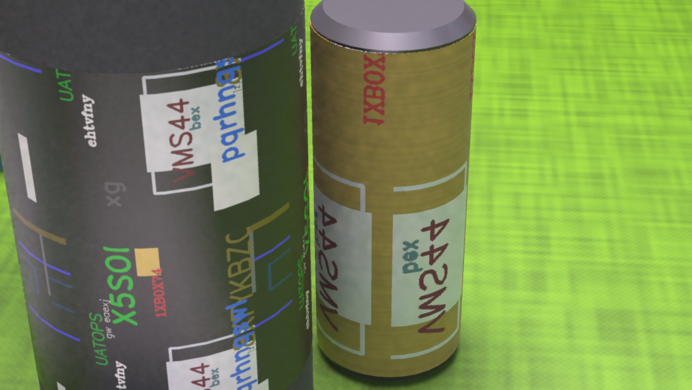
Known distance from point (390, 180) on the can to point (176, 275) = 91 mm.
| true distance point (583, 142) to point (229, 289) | 298 mm |
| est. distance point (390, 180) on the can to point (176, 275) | 91 mm |
